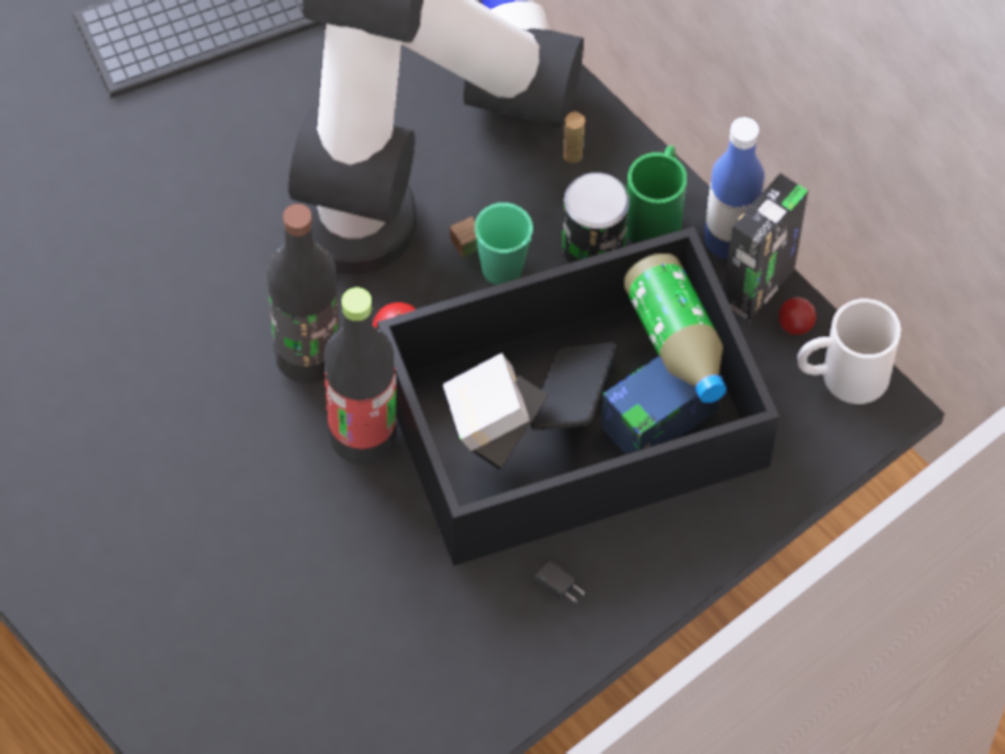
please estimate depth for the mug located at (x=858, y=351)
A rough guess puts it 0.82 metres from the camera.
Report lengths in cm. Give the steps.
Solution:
Real span ≈ 12.0 cm
Opposite edges: (829, 388), (889, 308)
Apparent span = √((889 - 829)² + (388 - 308)²) = 100 px
Focal length ≈ 3380 px
Depth = focal length · real span / apparent span = 3380 · 12.0 / 100 = 405.6 cm
